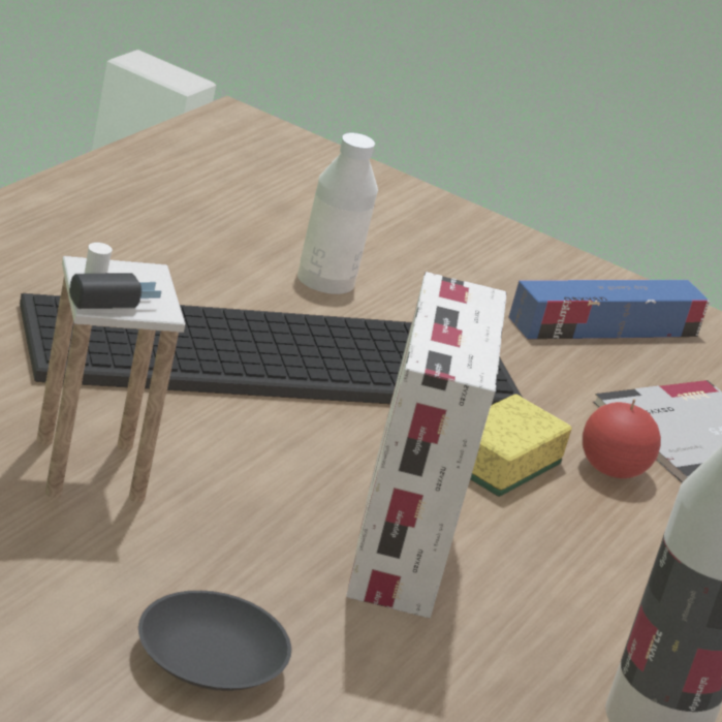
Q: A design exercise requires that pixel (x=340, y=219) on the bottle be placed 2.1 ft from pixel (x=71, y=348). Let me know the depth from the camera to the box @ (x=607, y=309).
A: 6.5 ft
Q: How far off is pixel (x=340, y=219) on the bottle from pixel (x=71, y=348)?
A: 1.6 ft
